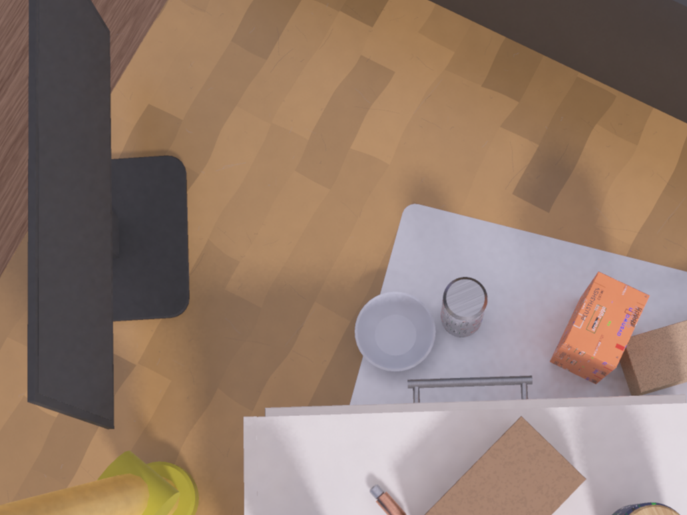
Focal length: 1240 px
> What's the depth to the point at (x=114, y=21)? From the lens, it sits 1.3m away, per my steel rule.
The depth is 1.3m.
